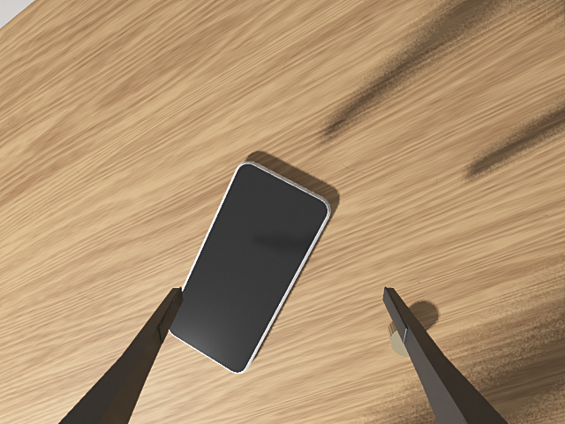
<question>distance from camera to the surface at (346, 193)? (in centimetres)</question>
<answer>21 cm</answer>
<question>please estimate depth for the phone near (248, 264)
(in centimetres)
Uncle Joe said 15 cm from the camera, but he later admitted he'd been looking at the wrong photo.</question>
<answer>22 cm</answer>
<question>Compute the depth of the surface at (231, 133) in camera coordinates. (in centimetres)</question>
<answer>22 cm</answer>
